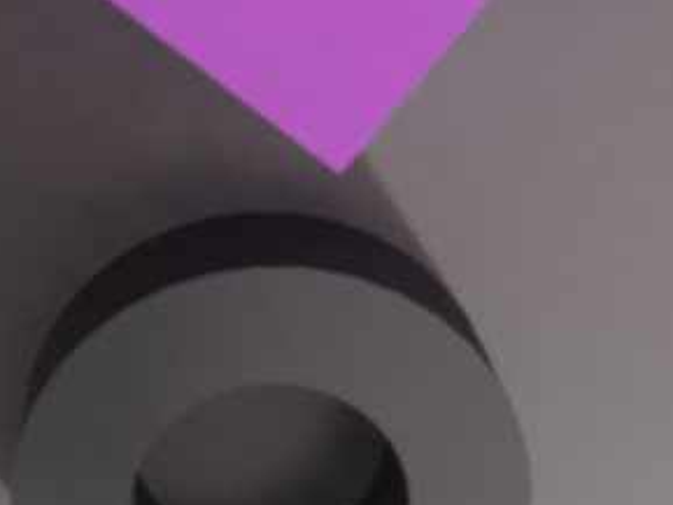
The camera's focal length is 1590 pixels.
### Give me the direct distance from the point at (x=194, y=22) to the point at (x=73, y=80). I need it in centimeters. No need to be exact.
approx. 6 cm

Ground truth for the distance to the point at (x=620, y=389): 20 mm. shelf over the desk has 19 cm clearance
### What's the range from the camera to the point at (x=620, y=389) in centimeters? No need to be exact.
About 20 cm, going by the photo. Is 20 mm a typo?

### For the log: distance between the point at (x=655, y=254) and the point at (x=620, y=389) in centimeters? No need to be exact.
approx. 2 cm

